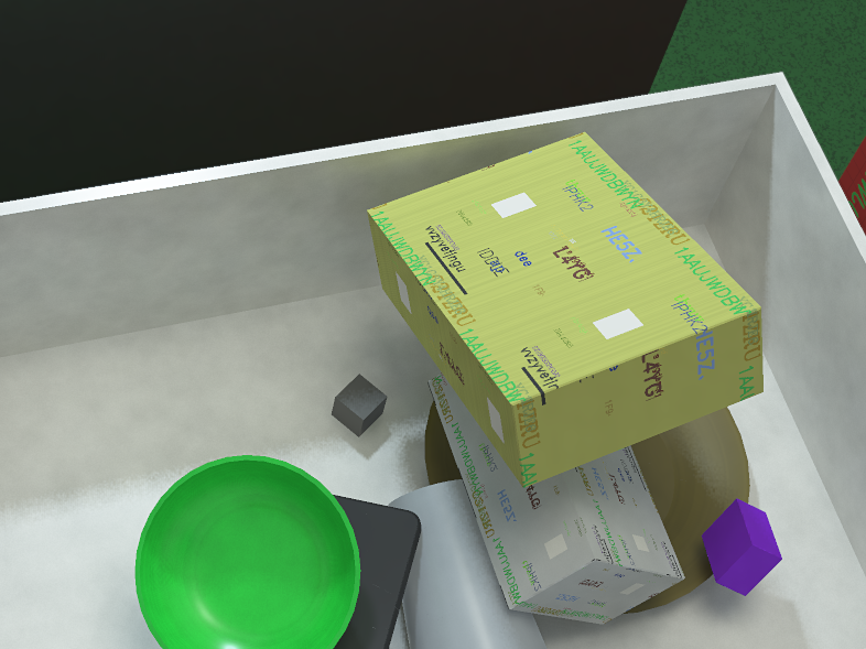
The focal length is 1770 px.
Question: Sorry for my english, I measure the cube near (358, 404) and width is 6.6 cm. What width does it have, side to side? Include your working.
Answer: Physical size = 6.6 cm (as stated)
There's nothing to calculate: the width is 6.6 cm.
